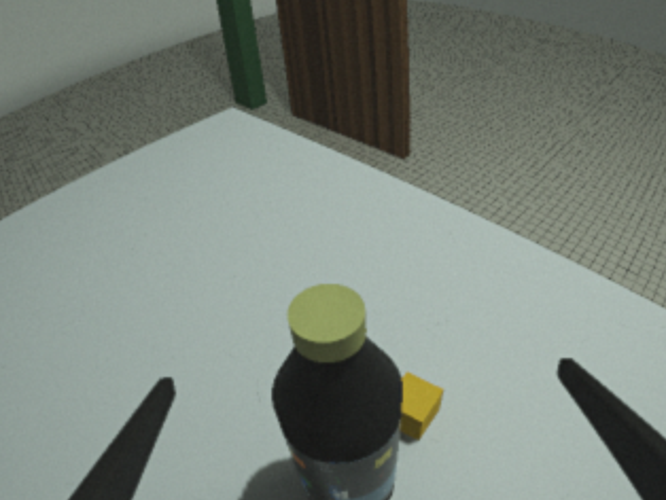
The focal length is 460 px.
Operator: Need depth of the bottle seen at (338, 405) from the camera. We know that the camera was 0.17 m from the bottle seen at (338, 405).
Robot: 0.17 m.
